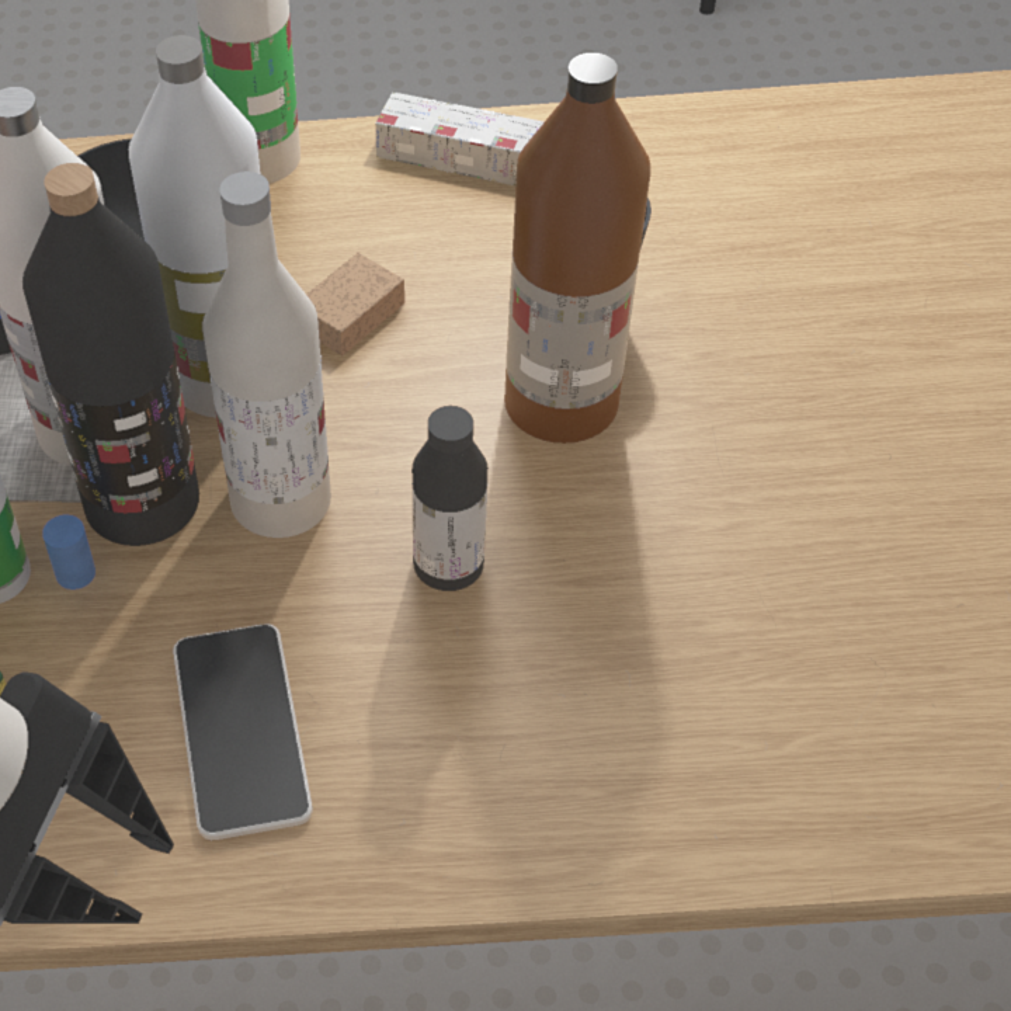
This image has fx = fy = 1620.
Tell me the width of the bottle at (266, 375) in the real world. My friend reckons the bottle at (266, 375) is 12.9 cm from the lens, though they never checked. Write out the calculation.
Distance ≈ 105.8 cm
Edge pixels: (207, 360), (319, 349)
Span in pixels = √((319 - 207)² + (360 - 349)²) = 113 px
Real span = distance × span in pixels / focal length = 105.8 × 113 / 1620 = 7.4 cm
